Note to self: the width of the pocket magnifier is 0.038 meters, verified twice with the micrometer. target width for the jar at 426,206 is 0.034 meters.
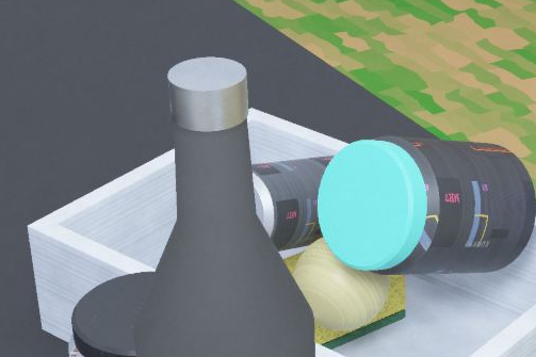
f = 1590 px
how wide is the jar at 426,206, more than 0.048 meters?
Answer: Yes.
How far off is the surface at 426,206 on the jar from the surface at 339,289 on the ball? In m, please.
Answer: Approx. 0.082 meters.
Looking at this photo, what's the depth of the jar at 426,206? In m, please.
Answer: Approx. 0.856 meters.
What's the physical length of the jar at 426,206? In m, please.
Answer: Approx. 0.129 meters.
